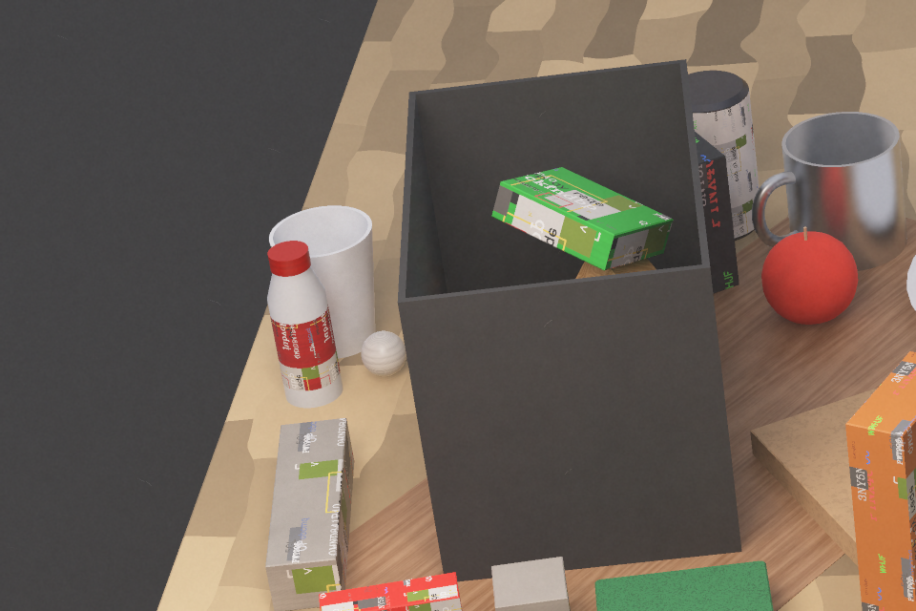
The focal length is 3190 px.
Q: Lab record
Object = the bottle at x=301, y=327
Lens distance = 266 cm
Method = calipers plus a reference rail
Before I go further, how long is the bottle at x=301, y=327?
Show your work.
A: Depth = 266.0 cm, as given
Opposite edges: (286, 242), (316, 406)
Size in the image = √((316 - 286)² + (406 - 242)²) = 167 px
True size = depth × size in the image / focal length = 266.0 × 167 / 3190 = 13.9 cm
